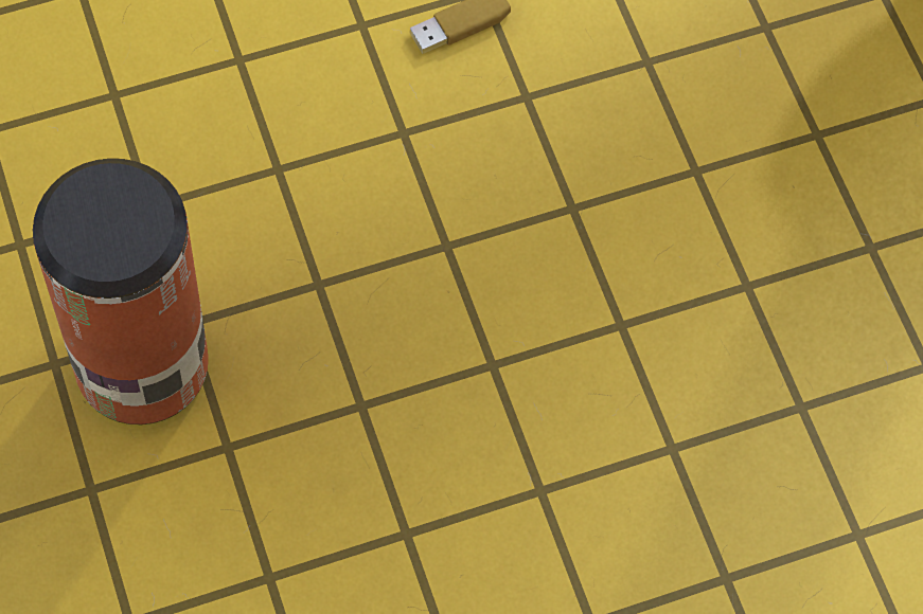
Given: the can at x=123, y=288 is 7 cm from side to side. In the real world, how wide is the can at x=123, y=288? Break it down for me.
Actual size ~ 7.0 cm, as given
No estimate is needed, so the answer is 7.0 cm.
